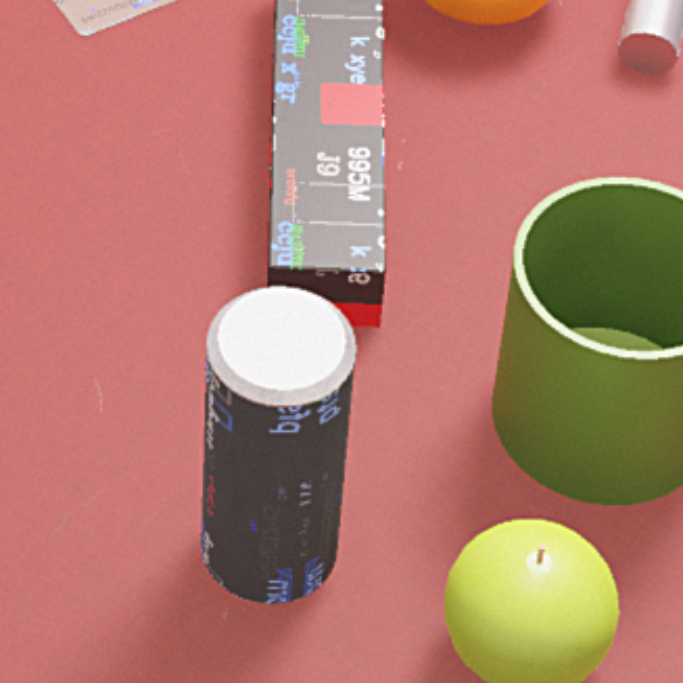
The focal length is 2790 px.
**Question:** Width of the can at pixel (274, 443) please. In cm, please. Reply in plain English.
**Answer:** Roughly 5.1 cm.

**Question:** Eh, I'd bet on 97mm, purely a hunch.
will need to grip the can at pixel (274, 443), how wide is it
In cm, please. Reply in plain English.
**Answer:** Looks like 5.1 cm.

